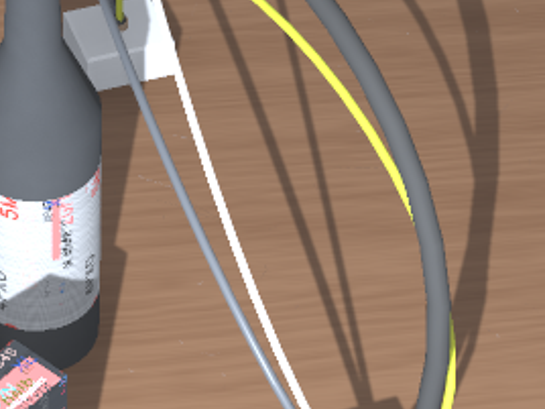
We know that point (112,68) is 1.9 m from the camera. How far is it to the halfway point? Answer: Going by the figure you gave, it's 0.95 m.
